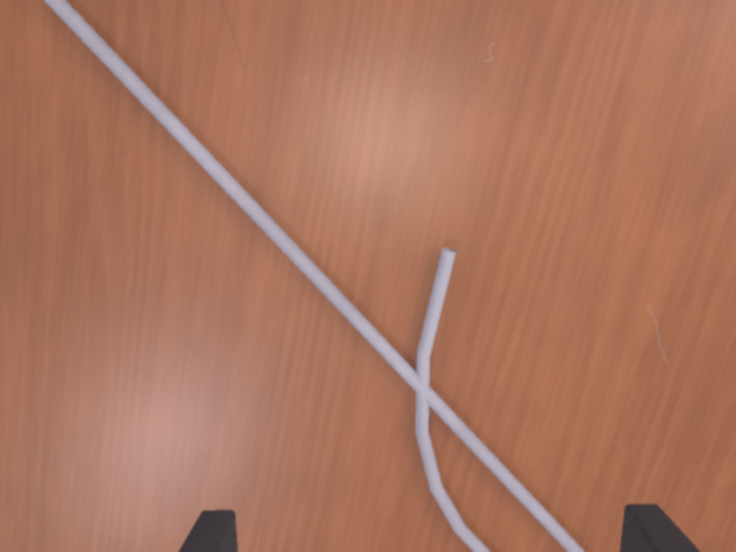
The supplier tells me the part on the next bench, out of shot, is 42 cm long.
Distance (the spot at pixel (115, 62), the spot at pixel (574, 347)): 17.1 cm
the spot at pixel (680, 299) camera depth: 21.9 cm
